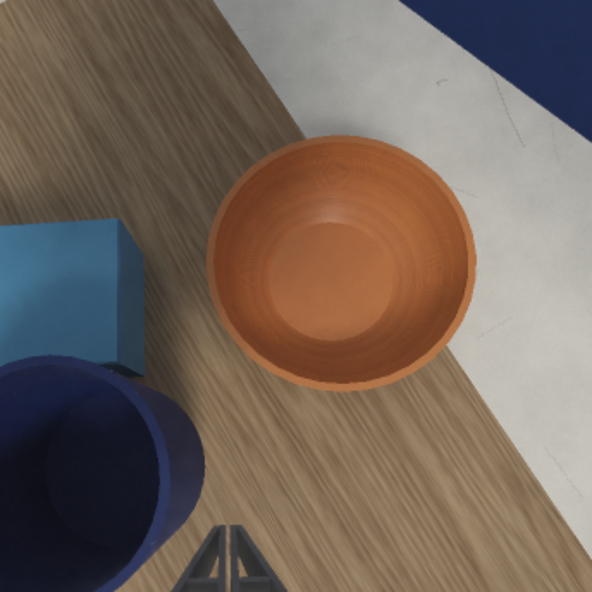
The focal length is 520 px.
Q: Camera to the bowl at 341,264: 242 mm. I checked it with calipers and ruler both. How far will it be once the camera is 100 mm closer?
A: 142 mm
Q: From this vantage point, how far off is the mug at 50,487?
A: 207 mm
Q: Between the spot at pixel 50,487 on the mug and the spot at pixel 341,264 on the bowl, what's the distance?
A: 162 mm
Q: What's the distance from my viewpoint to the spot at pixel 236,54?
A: 273 mm
